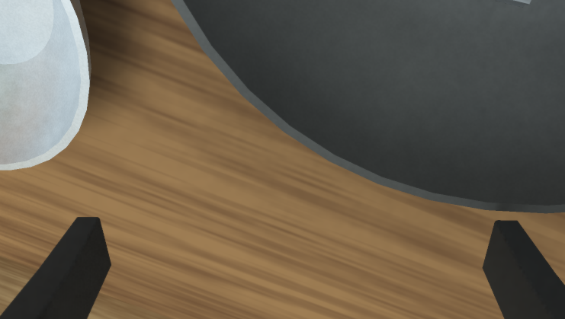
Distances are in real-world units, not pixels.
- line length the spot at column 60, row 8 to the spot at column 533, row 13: 15.7 centimetres.
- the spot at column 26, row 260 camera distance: 31.4 centimetres.
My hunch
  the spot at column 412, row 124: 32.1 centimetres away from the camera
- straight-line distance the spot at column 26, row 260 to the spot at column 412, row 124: 26.3 centimetres.
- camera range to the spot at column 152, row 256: 28 centimetres.
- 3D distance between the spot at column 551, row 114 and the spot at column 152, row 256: 21.1 centimetres.
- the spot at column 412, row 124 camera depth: 15.2 centimetres.
